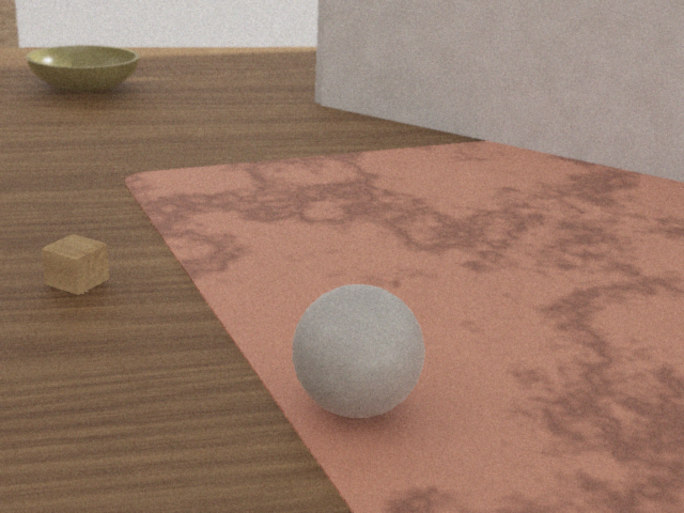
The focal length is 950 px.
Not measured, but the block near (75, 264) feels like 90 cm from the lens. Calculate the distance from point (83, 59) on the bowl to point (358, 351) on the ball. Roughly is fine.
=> about 52 cm
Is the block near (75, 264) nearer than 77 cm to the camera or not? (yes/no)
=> yes
